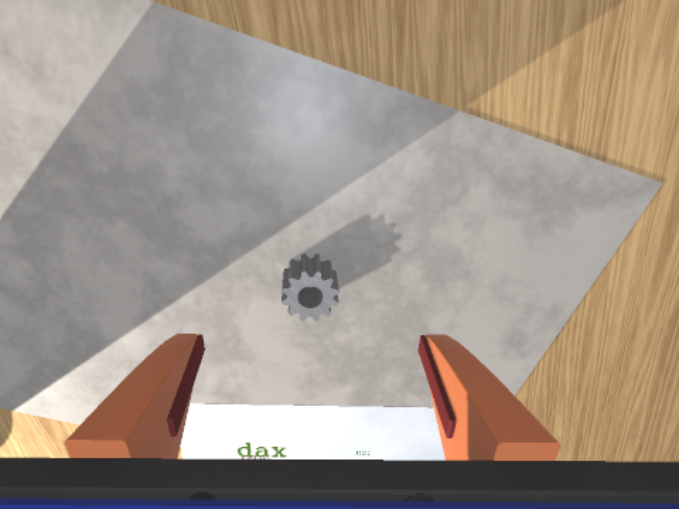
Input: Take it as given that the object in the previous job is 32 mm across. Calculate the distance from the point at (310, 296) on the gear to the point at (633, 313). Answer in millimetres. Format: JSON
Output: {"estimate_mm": 192}
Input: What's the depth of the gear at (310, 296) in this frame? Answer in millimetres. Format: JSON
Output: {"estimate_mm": 232}
